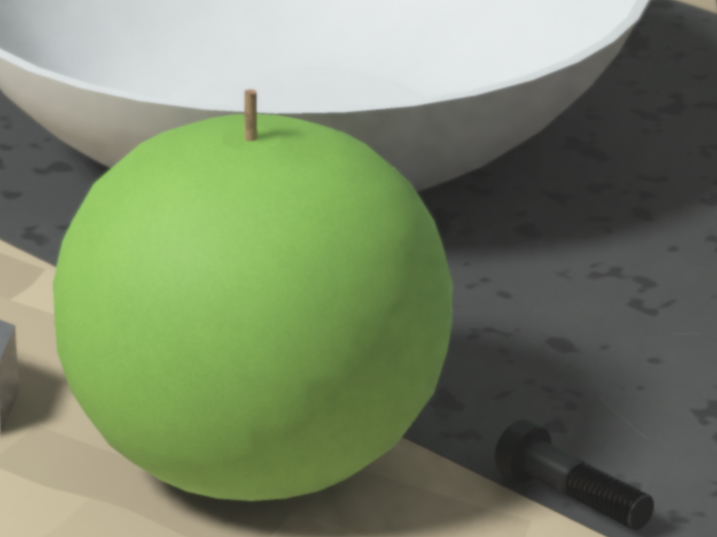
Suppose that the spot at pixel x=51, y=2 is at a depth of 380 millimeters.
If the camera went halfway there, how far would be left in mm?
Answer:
190
